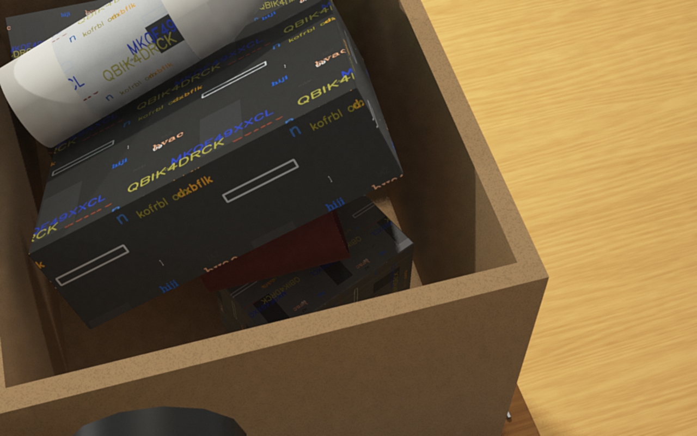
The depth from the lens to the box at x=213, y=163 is 57.4cm.
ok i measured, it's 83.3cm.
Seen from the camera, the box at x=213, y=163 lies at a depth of 83.3cm.
